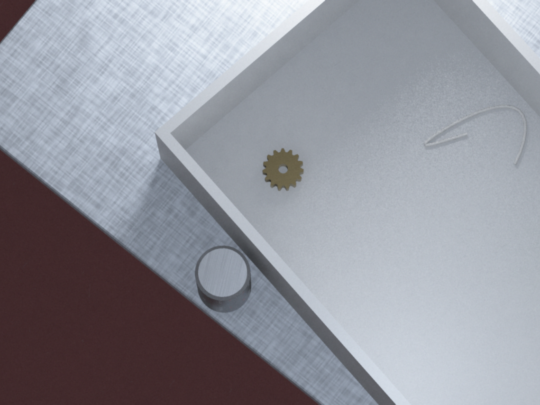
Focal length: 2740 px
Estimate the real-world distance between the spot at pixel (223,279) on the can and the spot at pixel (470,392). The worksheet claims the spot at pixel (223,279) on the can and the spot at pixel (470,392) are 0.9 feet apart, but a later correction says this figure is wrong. 1.1 feet
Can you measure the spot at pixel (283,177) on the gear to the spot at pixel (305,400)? 3.1 feet
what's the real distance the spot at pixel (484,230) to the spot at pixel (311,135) 0.8 feet
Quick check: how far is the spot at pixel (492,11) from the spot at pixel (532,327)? 1.3 feet
